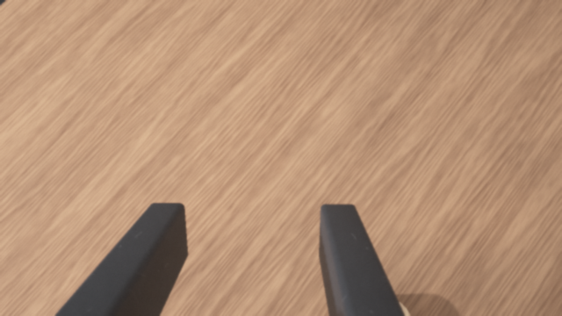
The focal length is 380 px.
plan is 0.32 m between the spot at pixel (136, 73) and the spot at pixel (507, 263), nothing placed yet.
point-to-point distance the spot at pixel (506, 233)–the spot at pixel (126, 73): 0.38 m
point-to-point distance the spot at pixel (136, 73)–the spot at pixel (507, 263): 0.38 m
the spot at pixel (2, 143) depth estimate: 0.39 m
